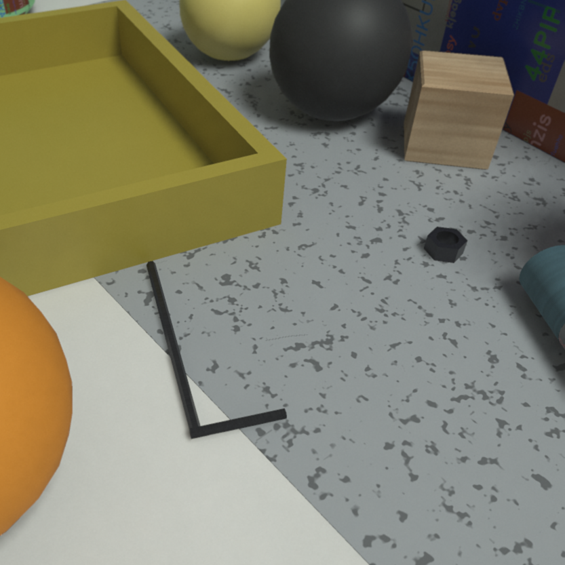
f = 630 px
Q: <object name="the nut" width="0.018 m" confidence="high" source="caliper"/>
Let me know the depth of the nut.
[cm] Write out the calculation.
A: Physical size ≈ 1.8 cm (given)
Edges: (431, 231), (458, 258)
Size in the image = √((458 − 431)² + (258 − 231)²) = 38 px
Distance from the camera = focal length × physical size / size in the image = 630 × 1.8 / 38 = 29.8 cm
